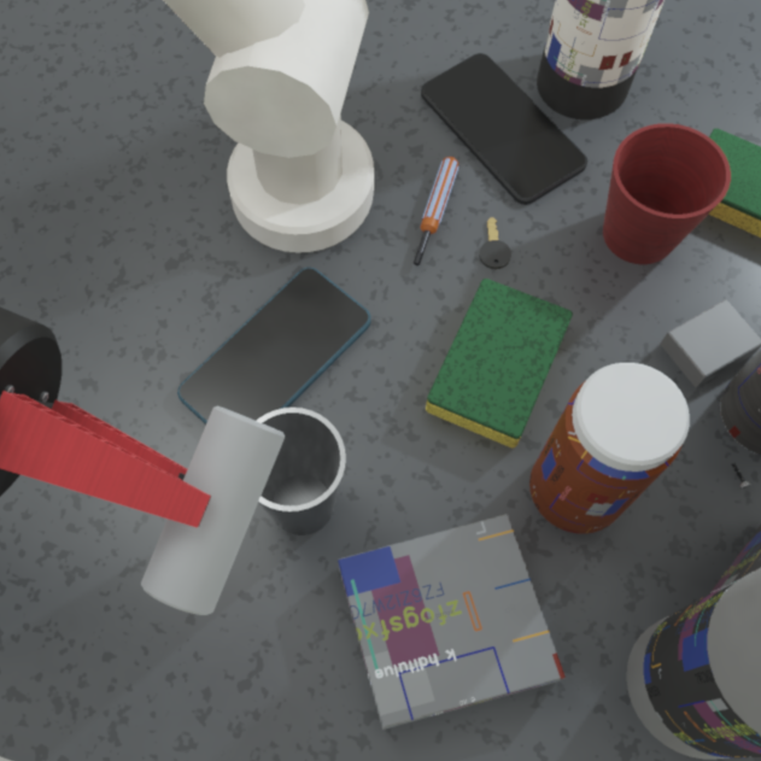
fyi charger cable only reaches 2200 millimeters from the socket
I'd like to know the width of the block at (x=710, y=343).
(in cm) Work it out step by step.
Distance ~ 67.1 cm
Endpoints: (675, 363), (745, 323)
Size in the image = sqrt((745 - 675)**2 + (363 - 323)**2) = 81 px
Focal length ~ 940 px
Physical size = distance * size in the image / focal length = 67.1 * 81 / 940 = 5.8 cm
